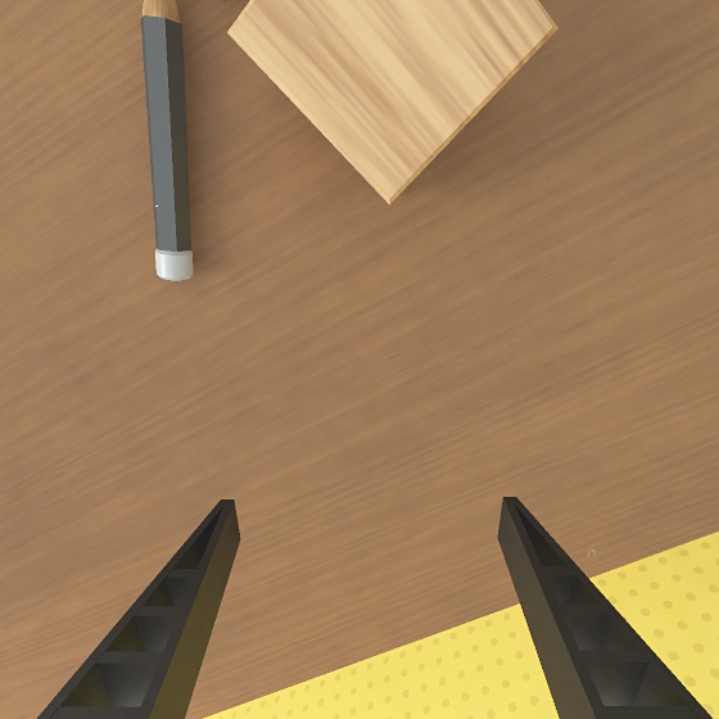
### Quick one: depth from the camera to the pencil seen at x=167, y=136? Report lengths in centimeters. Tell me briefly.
Roughly 11.9 centimeters.

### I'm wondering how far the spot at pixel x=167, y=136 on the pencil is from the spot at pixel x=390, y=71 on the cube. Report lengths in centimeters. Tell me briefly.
I get 6.6 centimeters.

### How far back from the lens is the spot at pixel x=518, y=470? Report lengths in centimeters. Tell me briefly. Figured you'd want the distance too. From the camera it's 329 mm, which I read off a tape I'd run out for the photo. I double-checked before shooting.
Using the given value, 32.9 centimeters.

